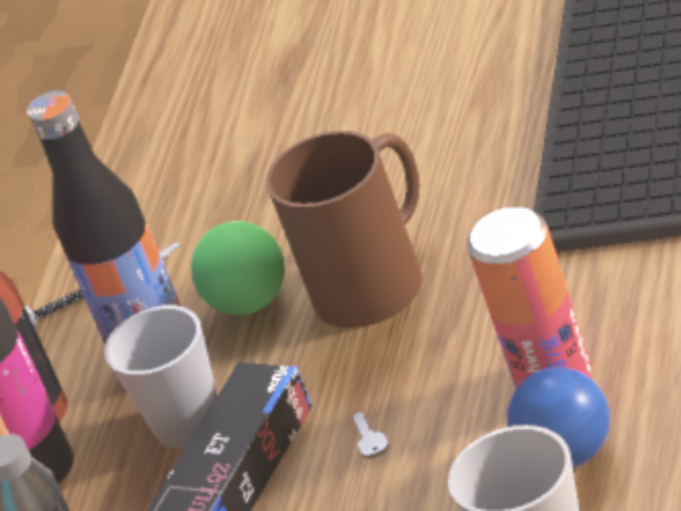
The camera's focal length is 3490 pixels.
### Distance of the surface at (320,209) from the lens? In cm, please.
236 cm.

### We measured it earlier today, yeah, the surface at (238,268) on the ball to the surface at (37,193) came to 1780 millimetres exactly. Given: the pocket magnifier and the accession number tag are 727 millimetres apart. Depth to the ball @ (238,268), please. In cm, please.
243 cm.

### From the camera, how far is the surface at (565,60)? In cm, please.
257 cm.

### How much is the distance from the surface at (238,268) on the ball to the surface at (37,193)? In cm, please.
178 cm.

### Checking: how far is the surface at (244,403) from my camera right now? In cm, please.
234 cm.

